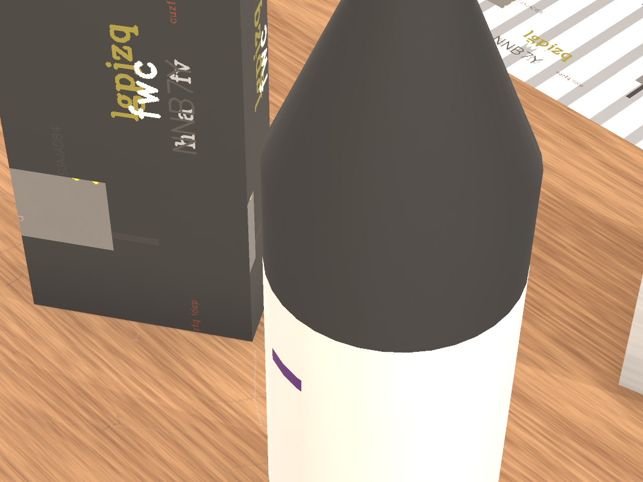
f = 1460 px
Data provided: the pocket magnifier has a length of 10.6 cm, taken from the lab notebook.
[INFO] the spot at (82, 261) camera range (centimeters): 58.6
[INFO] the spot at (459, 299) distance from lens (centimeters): 38
